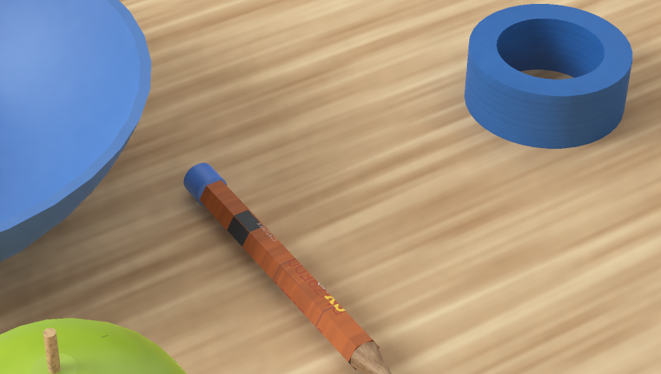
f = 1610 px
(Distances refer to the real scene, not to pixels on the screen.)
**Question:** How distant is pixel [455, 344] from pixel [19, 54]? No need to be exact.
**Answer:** 16 centimetres

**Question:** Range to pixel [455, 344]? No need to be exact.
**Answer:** 41 centimetres

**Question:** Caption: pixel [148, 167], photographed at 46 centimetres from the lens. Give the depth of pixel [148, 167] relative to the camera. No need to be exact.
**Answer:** 46 centimetres

